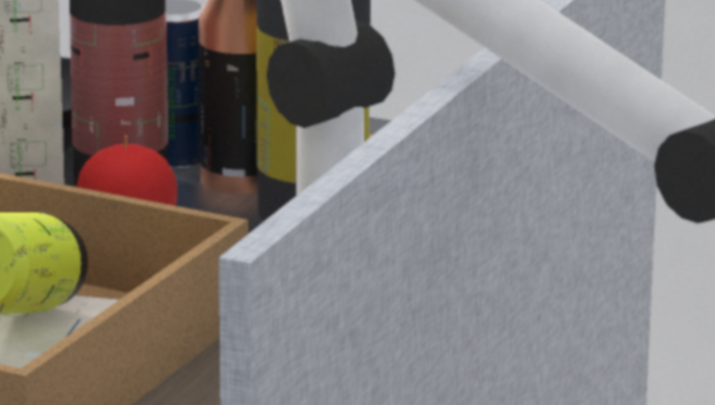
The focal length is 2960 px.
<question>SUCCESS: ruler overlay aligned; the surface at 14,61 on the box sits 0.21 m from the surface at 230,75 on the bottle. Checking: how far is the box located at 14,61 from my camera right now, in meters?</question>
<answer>The depth is 2.2 m.</answer>
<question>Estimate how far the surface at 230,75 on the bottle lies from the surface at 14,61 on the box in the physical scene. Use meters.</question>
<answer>Straight line: 0.21 m.</answer>
